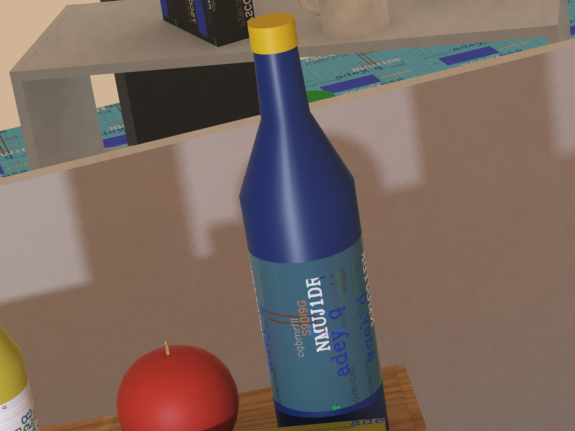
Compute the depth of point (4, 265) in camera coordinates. Depth: 172 centimetres.
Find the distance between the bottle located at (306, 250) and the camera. It's 119 centimetres away.
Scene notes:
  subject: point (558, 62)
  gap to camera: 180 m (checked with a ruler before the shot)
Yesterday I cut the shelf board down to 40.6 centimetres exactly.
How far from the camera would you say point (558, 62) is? I think there's been a mix-up: it looks like 181.9 centimetres, not 180 m.
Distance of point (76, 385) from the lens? Approximately 178.3 centimetres.
